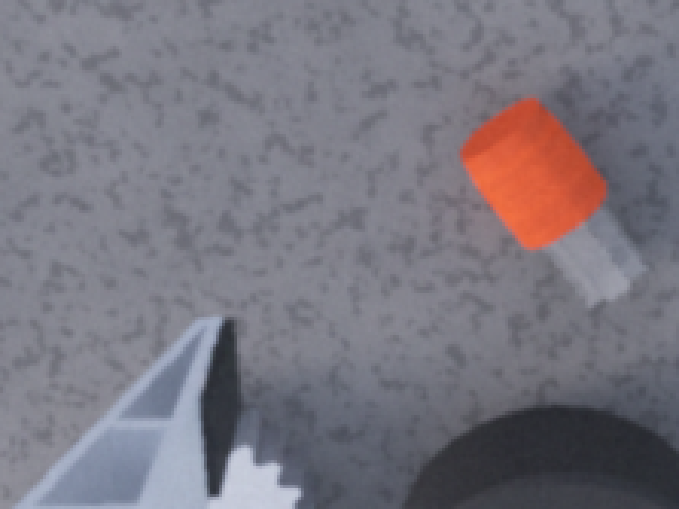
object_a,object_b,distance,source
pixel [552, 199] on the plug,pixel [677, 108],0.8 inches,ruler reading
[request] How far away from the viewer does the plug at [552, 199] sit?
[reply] Approx. 5.9 inches.
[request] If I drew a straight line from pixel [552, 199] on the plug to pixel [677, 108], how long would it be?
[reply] 0.8 inches.
